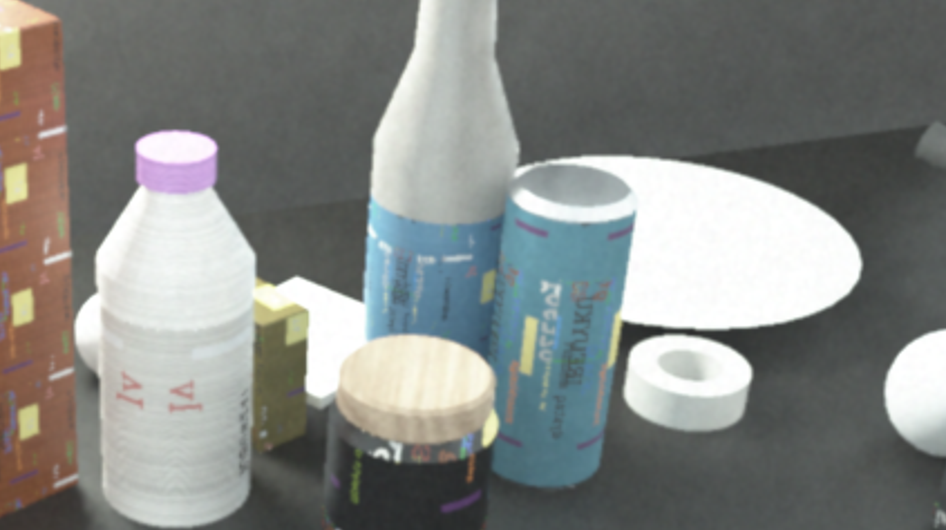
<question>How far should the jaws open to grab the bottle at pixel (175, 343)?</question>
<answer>Around 0.06 m, I'd say.</answer>
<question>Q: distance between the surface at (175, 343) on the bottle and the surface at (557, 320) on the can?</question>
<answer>0.156 m or so.</answer>
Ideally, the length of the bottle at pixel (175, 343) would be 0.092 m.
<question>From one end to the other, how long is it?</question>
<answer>around 0.162 m</answer>
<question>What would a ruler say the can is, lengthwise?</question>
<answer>Roughly 0.14 m.</answer>
